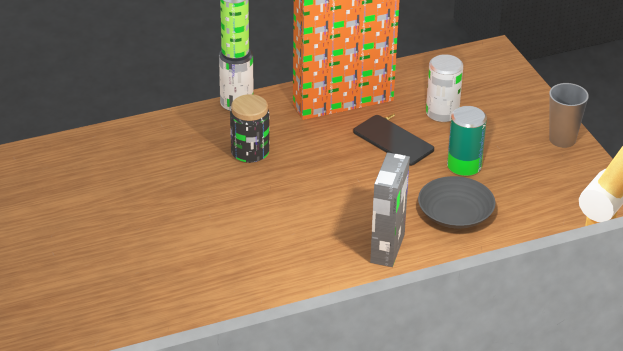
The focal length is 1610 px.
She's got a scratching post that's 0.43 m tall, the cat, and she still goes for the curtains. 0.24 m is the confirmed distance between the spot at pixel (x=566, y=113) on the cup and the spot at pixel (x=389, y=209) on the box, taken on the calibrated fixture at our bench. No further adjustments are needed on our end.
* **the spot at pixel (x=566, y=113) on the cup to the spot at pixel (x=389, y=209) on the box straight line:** 0.24 m
